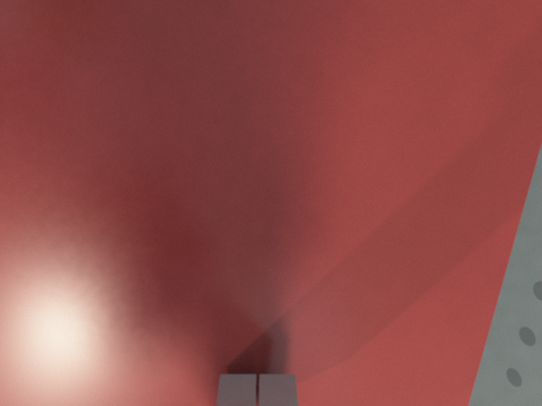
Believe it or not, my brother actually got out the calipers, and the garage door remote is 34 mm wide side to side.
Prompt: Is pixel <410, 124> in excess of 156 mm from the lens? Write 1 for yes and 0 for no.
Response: 0

